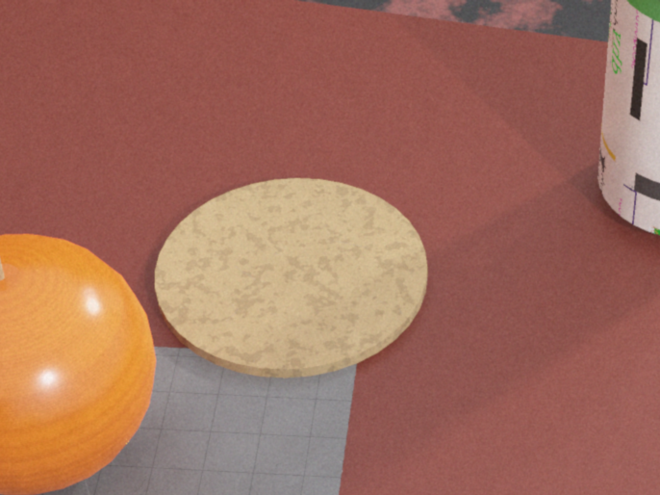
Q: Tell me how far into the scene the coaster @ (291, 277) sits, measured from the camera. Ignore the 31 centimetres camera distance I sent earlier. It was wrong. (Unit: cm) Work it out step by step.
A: Actual span ≈ 9.0 cm
Edges: (155, 277), (426, 277)
Apparent span = 426 - 155 = 271 px
Focal length ≈ 1830 px
Distance = focal length · actual span / apparent span = 1830 · 9.0 / 271 = 60.8 cm
